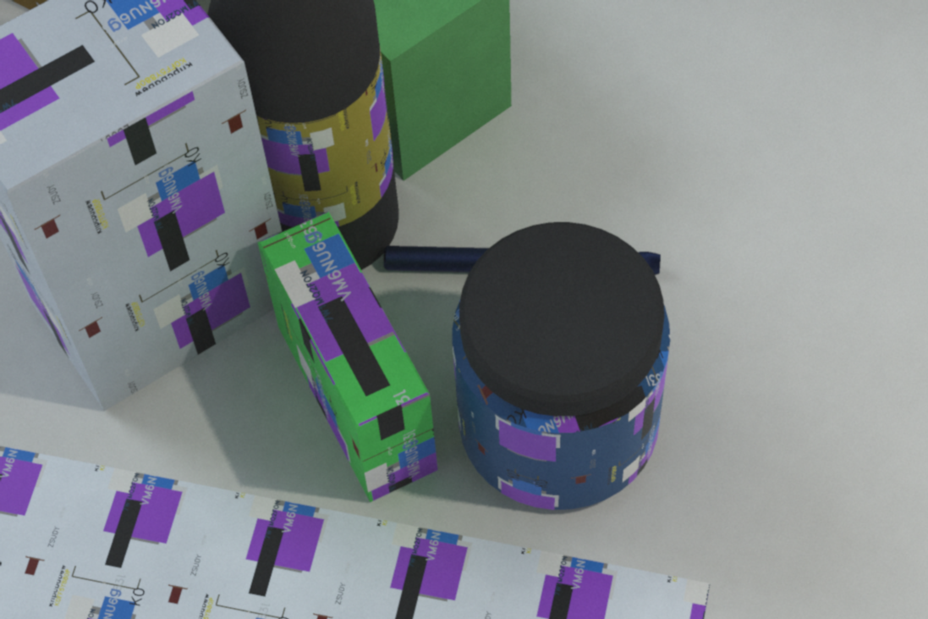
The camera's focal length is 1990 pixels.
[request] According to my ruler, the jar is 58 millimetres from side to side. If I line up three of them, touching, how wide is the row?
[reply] 174 millimetres
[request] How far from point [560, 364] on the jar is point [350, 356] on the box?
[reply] about 63 millimetres
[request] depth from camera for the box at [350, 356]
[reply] about 553 millimetres
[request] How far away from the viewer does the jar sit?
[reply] about 529 millimetres
